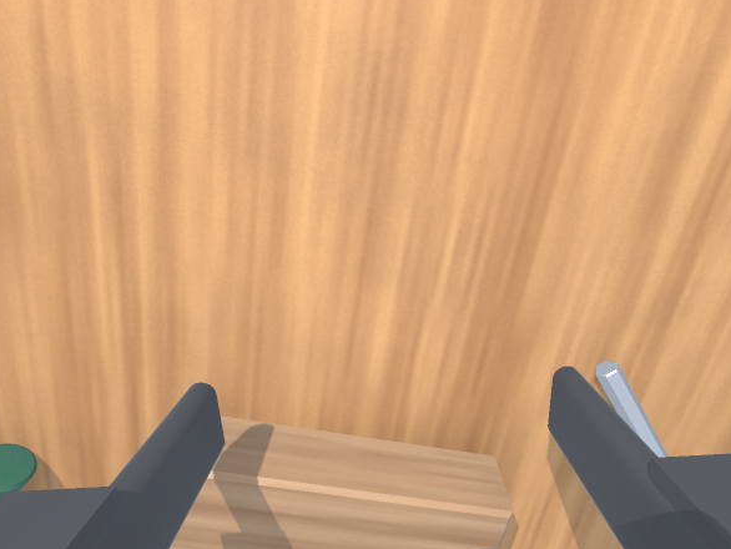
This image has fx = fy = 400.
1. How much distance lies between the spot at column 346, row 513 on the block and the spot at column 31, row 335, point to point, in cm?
10.6 cm
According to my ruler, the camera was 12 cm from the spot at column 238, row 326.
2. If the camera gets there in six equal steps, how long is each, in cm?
2 cm
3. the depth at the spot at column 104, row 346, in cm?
12.4 cm
